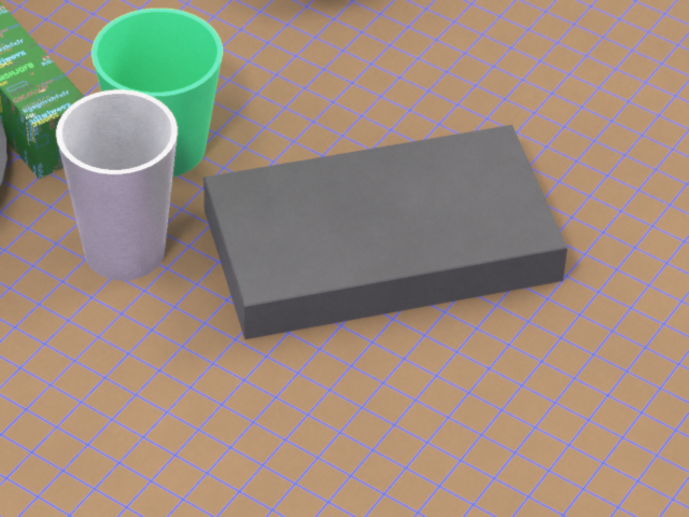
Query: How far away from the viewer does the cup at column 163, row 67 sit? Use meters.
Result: 1.49
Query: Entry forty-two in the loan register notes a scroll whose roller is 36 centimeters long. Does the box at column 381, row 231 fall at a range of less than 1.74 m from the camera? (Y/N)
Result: Y
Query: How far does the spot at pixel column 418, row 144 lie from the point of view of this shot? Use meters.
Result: 1.46
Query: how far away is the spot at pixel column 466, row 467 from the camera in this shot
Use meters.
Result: 1.33
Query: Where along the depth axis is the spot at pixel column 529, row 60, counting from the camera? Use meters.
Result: 1.56
